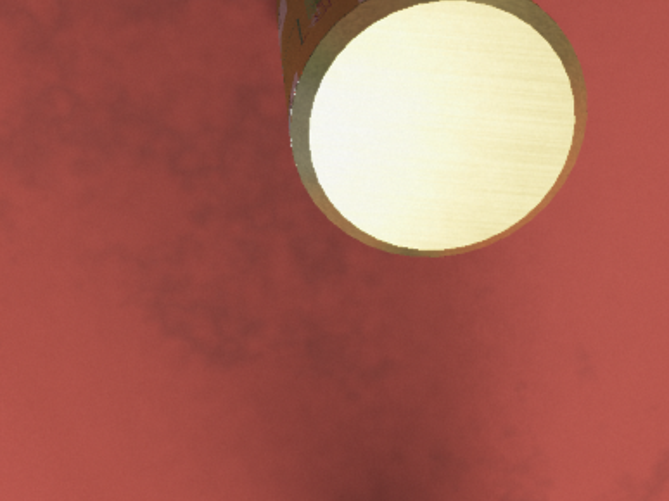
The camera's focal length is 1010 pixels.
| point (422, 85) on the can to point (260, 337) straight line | 188 mm |
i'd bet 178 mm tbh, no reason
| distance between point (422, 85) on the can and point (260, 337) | 188 mm |
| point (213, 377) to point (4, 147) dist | 120 mm |
